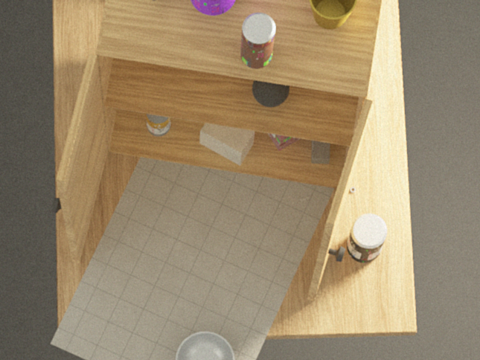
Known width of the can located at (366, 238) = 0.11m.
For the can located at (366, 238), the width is 0.11m.
